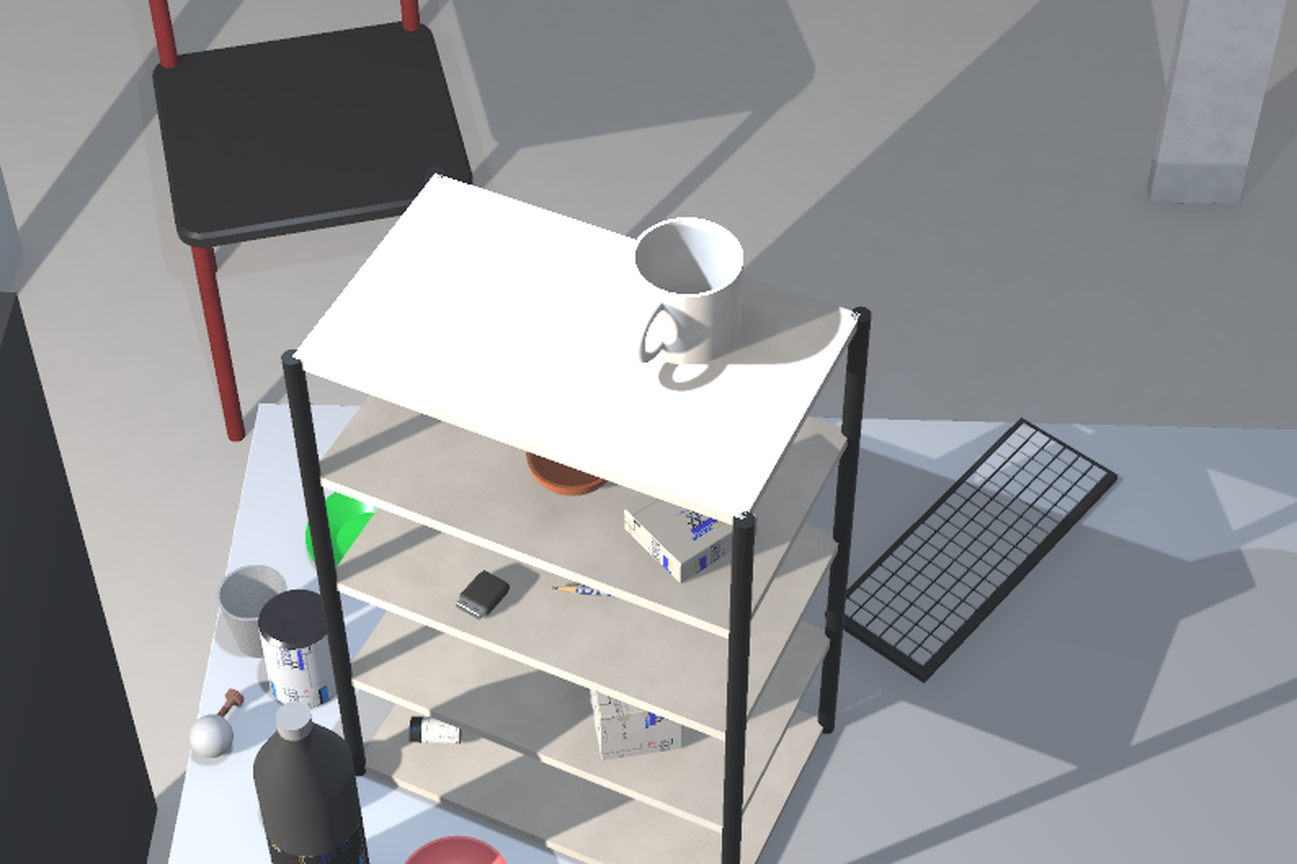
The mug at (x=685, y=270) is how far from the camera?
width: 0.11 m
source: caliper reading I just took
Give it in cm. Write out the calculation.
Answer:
Real span ≈ 11.0 cm (given)
Endpoints: (632, 290), (740, 290)
Span in the image = 740 − 632 = 108 px
Focal length ≈ 2450 px
Distance = focal length × real span / span in the image = 2450 × 11.0 / 108 = 249.5 cm
